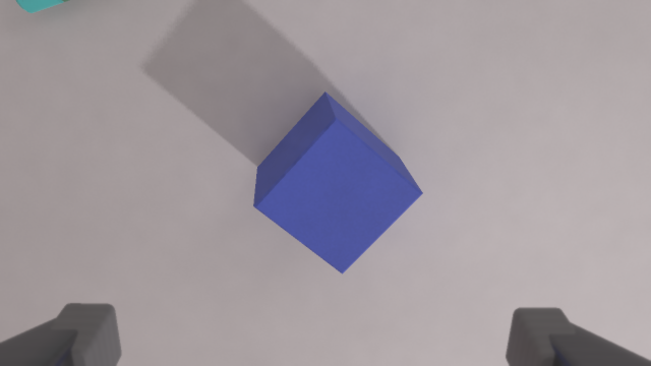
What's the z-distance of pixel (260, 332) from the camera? 21.6 cm
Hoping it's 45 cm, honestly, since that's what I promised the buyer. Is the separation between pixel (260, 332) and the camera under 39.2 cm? yes
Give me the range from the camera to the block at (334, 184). 15.8 cm
